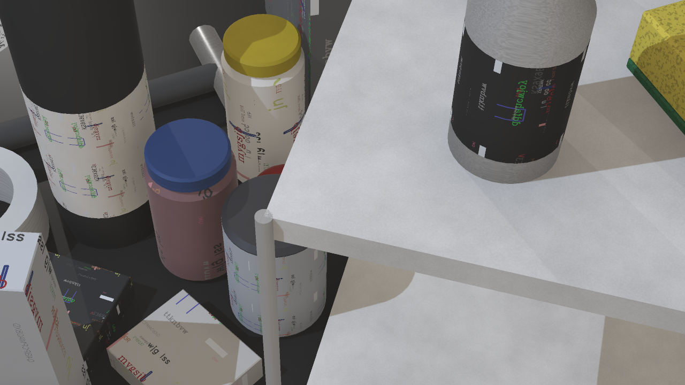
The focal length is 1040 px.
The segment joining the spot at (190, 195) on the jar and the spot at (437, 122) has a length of 0.26 m.
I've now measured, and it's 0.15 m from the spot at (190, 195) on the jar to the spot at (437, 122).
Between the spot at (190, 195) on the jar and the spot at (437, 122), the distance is 0.15 m.
